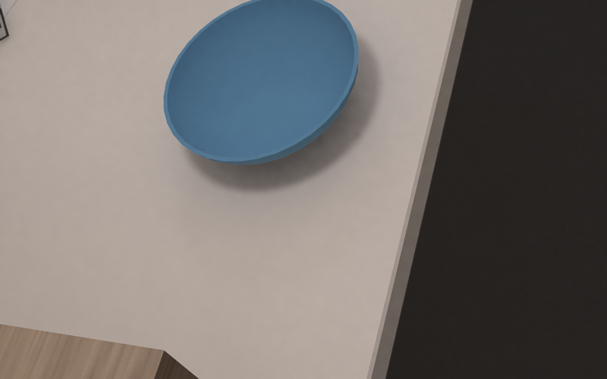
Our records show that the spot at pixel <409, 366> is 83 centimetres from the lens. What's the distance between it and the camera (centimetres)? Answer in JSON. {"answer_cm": 83}
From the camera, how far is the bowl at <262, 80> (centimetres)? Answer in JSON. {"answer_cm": 47.1}
